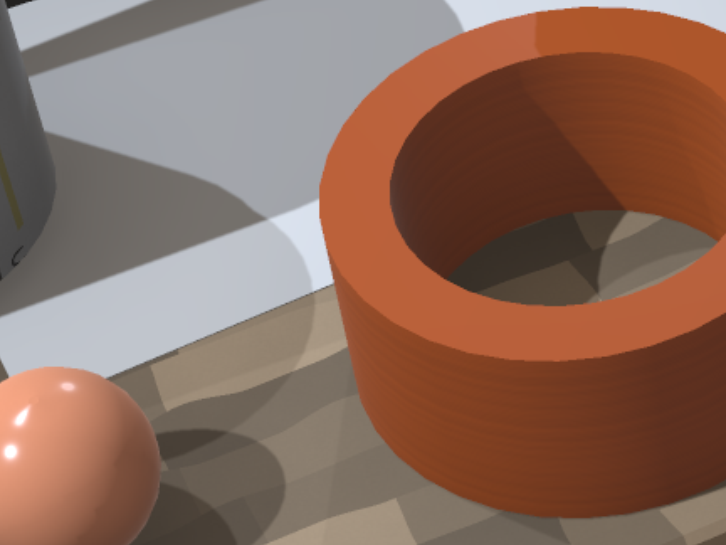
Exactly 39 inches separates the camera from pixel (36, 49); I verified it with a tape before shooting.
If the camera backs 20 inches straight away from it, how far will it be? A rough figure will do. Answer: 59 inches.
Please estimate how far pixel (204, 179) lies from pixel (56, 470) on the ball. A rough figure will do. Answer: About 6 inches.
